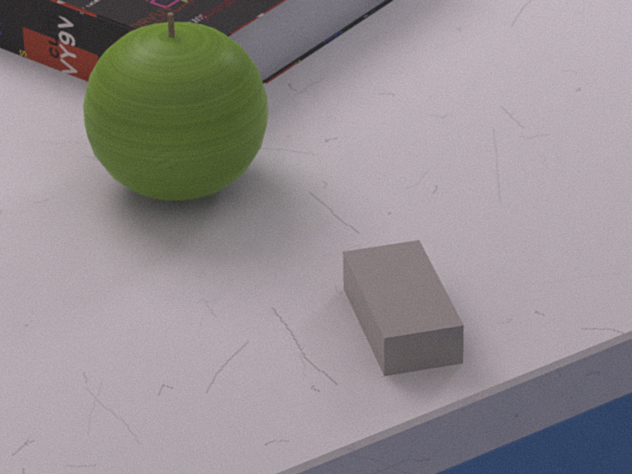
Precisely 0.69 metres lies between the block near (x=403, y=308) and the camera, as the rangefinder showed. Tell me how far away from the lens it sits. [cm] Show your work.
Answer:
Distance ≈ 69.0 cm (from the question)
No estimate is needed, so the answer is 69.0 cm.
